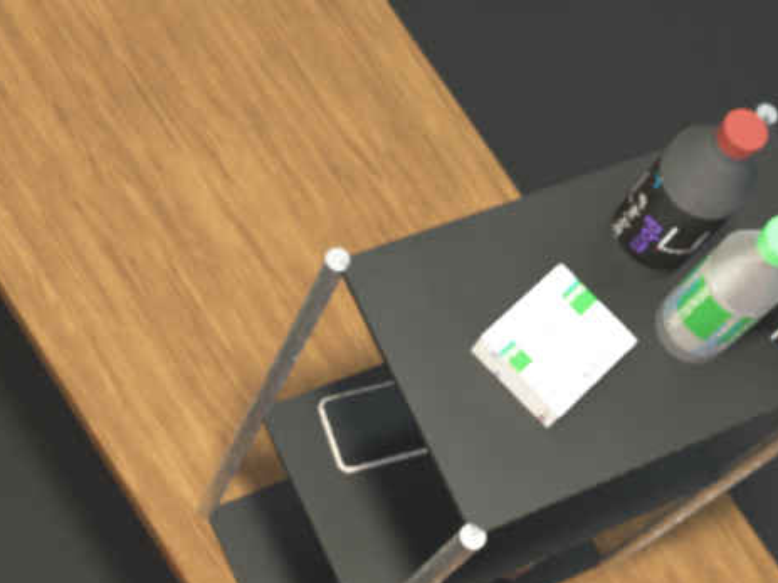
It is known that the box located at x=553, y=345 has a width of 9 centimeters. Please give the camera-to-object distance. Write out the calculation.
Actual span ~ 9.0 cm (as stated)
Edges: (509, 388), (596, 301)
Span in the image = sqrt((596 - 509)**2 + (388 - 301)**2) = 123 px
Focal length ~ 1670 px
Depth = focal length * actual span / span in the image = 1670 * 9.0 / 123 = 122.2 cm
